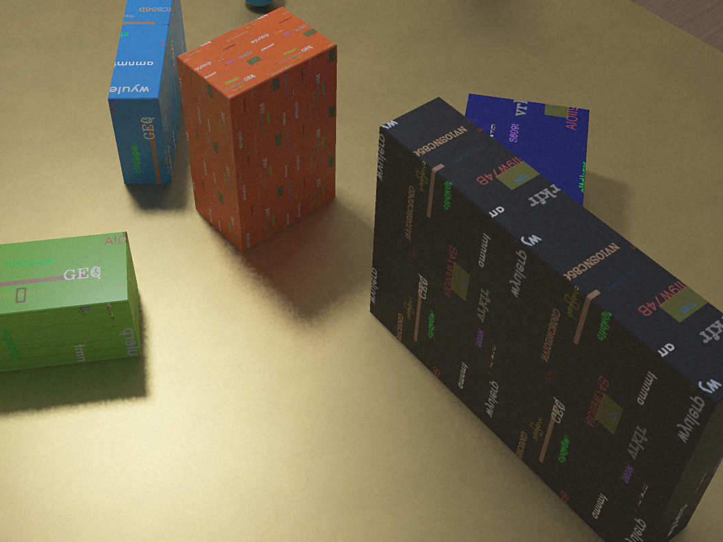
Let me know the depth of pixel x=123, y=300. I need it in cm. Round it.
71 cm
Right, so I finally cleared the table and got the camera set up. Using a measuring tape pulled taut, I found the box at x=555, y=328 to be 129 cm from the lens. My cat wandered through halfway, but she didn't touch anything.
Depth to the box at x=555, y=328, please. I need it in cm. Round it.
129 cm
